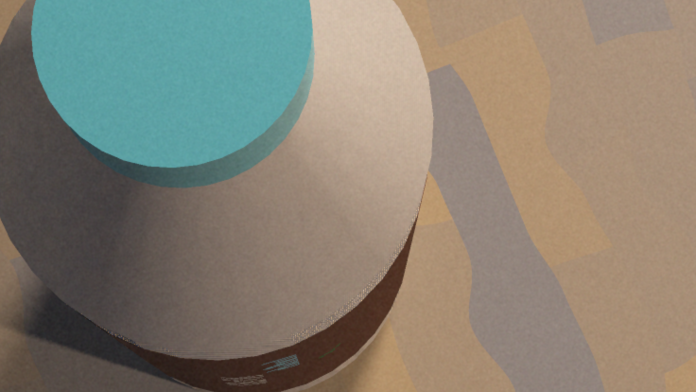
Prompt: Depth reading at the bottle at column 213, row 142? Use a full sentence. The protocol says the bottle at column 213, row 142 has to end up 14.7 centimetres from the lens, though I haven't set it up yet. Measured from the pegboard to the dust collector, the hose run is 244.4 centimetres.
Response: Measured from the camera, the bottle at column 213, row 142 is 19.7 centimetres away.

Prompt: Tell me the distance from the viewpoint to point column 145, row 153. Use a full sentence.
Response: The distance from the camera to point column 145, row 153 is 19.7 centimetres.

